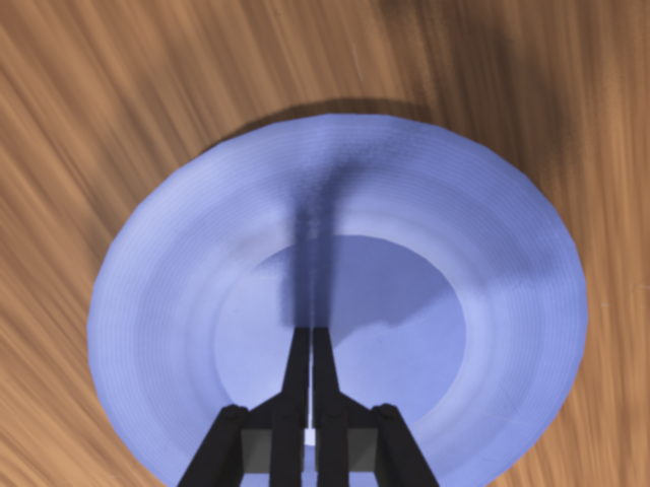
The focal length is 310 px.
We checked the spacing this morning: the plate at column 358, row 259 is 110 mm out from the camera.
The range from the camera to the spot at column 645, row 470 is 160 mm.
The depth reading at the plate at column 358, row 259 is 110 mm.
